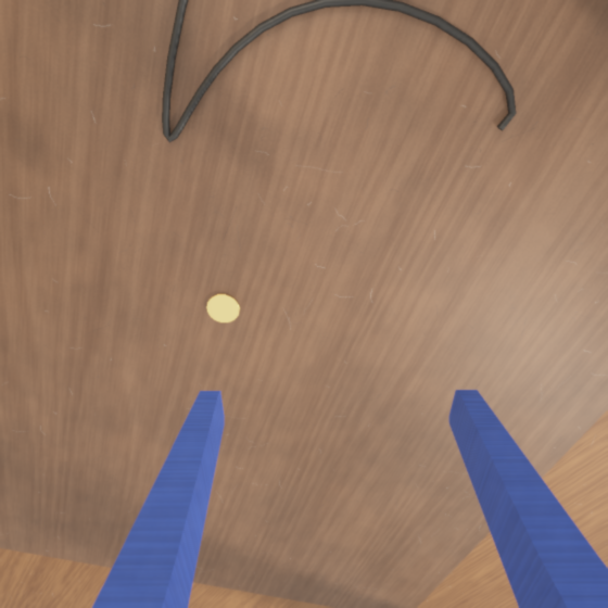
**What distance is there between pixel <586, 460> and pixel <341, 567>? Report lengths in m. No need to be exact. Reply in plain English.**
The straight-line distance between pixel <586, 460> and pixel <341, 567> is 0.23m.

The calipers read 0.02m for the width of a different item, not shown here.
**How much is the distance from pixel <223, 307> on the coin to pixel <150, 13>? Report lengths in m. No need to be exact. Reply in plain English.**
The Euclidean distance from pixel <223, 307> on the coin to pixel <150, 13> measures 0.14m.

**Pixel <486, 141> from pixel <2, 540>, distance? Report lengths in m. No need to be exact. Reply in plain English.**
Measured point to point, pixel <486, 141> and pixel <2, 540> are 0.48m apart.

